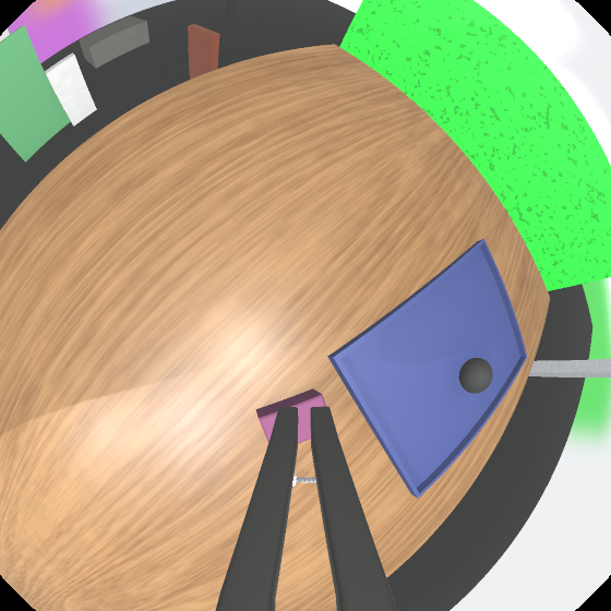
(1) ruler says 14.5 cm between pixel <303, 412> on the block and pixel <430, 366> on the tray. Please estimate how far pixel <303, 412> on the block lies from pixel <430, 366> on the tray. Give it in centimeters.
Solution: 14.5
